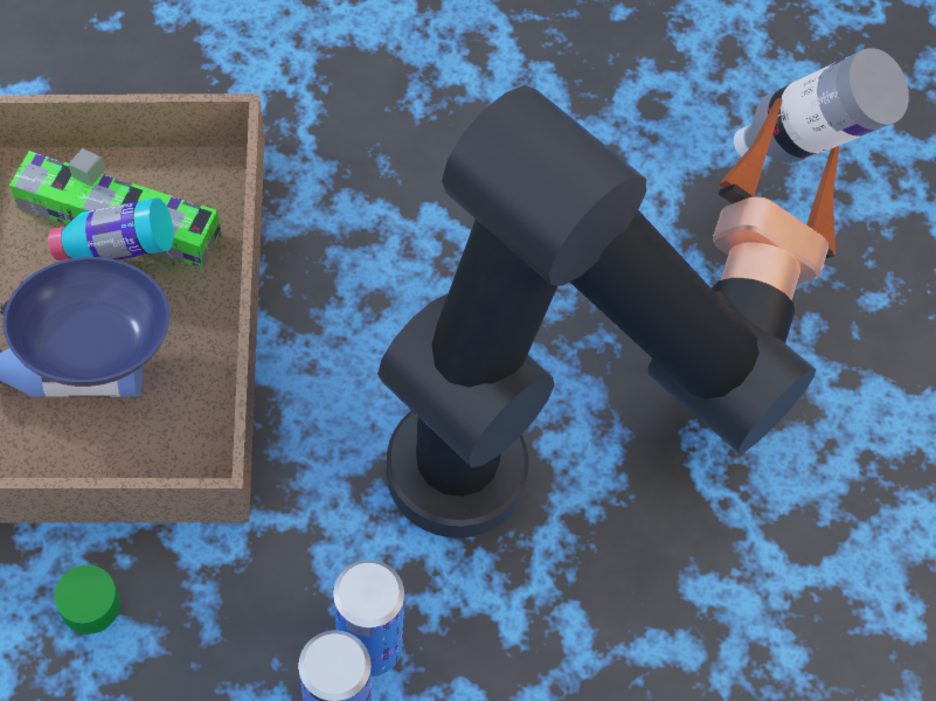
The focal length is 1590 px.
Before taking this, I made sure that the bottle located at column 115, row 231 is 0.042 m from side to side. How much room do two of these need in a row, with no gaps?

0.084 m.

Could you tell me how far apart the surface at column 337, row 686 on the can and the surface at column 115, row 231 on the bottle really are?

0.436 m.

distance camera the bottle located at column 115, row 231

1.296 m.

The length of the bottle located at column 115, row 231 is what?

0.105 m.

